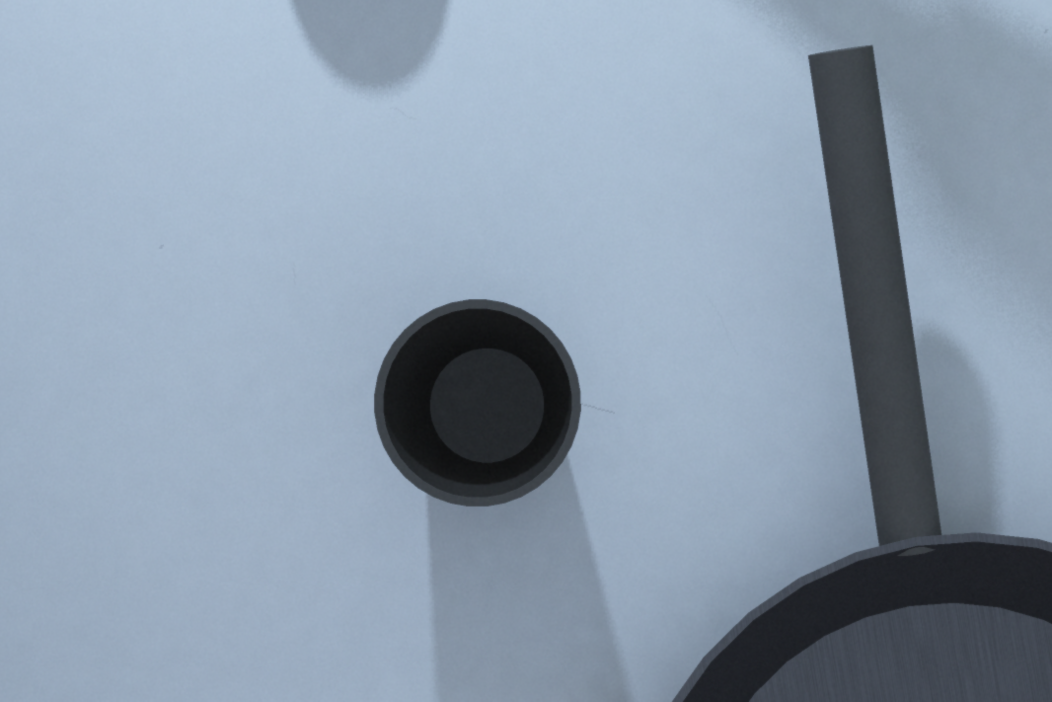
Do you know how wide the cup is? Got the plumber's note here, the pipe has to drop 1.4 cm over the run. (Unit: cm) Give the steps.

Distance ~ 68.5 cm
Edge pixels: (374, 402), (580, 402)
Span in the image = 580 - 374 = 206 px
Focal length ~ 2120 px
Real span = distance * span in the image / focal length = 68.5 * 206 / 2120 = 6.7 cm
